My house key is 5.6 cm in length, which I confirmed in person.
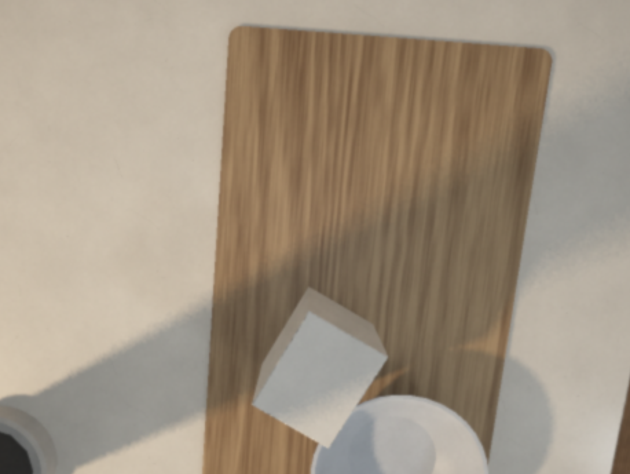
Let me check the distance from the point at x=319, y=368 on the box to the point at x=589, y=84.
28.6 cm
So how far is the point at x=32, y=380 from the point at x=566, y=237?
44.3 cm
